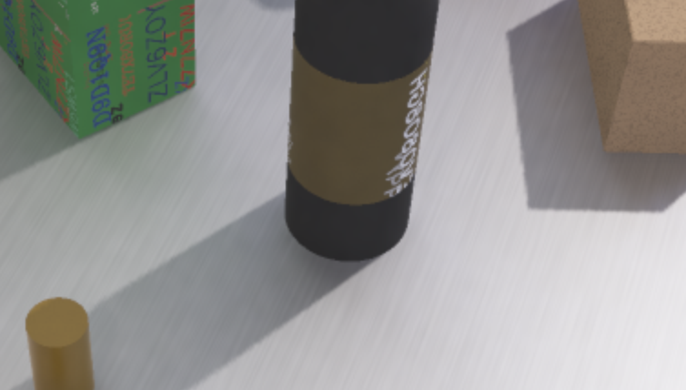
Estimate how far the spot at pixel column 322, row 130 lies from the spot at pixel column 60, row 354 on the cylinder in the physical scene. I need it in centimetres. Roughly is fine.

15cm

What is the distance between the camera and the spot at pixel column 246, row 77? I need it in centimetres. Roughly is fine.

84cm

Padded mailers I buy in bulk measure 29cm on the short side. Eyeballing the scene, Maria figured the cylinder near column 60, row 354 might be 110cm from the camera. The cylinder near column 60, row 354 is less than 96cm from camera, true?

yes

